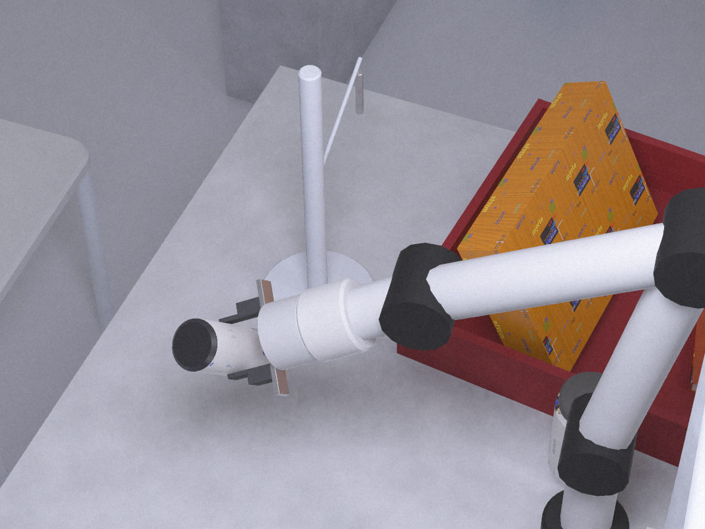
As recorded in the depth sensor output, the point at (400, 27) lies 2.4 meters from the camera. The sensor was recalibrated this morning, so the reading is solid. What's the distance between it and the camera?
2.4 meters
